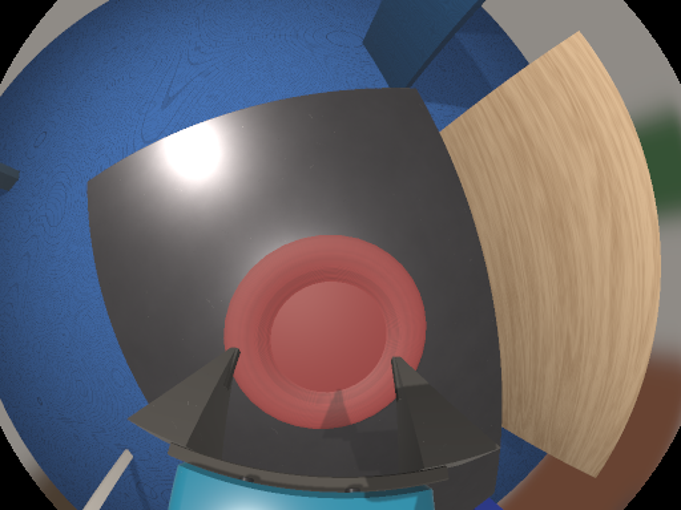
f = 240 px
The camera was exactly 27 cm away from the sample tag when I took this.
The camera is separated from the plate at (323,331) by 26 cm.
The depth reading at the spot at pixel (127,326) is 21 cm.
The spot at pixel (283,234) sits 26 cm from the camera.
